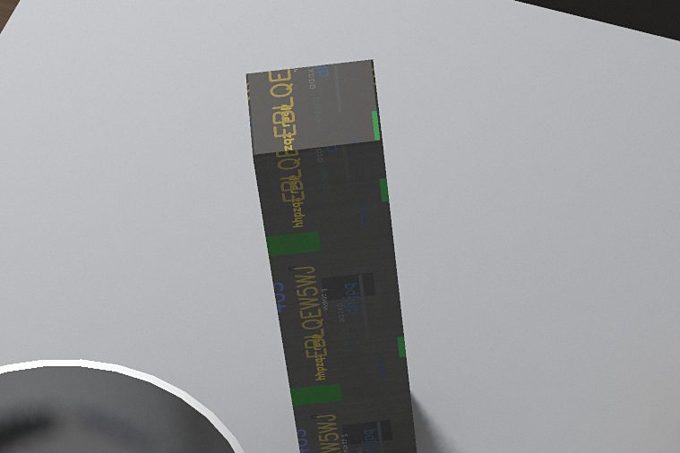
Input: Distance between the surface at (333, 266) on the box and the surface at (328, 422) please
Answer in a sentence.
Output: Measured point to point, the surface at (333, 266) on the box and the surface at (328, 422) are 96 millimeters apart.
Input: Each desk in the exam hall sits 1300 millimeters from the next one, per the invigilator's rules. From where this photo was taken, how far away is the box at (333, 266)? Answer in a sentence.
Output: Measured from the camera, the box at (333, 266) is 1163 millimeters away.
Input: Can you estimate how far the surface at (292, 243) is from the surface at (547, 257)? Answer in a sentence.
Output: The distance from the surface at (547, 257) to the surface at (292, 243) is 200 millimeters.
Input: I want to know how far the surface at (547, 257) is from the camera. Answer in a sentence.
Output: The scene depth at the surface at (547, 257) is 1325 millimeters.
